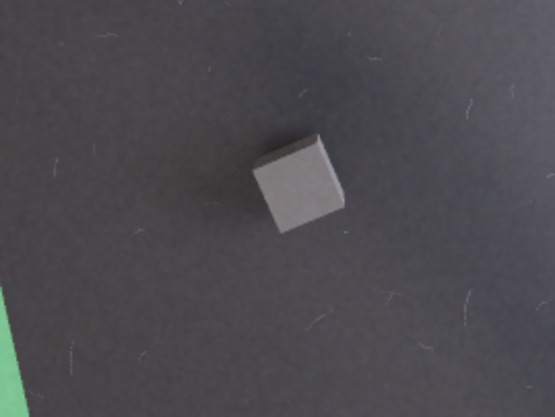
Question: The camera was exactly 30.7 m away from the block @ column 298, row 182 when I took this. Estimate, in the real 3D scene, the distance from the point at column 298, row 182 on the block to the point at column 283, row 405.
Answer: 9.8 cm

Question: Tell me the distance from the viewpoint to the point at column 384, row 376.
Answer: 34.8 cm

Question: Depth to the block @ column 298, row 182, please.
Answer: It looks closer to 30.7 cm, so I'd double-check that 30.7 m.

